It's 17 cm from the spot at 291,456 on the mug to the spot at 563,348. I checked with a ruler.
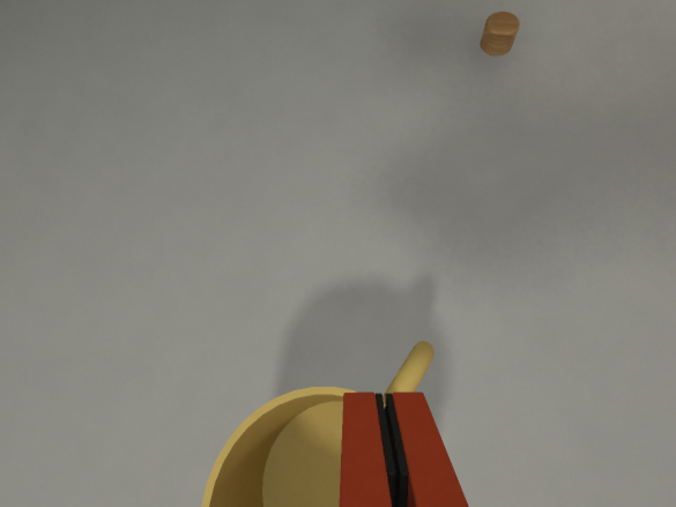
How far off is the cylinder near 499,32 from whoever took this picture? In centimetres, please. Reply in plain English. It's 31.1 cm away.
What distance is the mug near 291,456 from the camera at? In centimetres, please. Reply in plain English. It's 23.3 cm away.
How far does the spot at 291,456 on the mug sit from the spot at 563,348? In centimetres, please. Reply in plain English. Based on your figure, 17 cm.
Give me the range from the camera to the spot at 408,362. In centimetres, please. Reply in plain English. Depth: 18.2 cm.
